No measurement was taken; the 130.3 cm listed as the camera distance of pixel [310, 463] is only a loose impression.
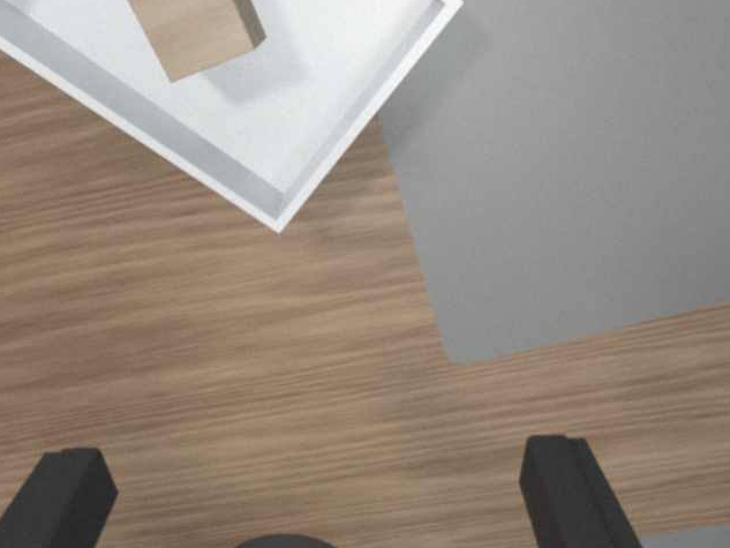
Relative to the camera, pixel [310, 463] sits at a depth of 31.8 cm.
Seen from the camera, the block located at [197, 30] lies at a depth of 16.4 cm.
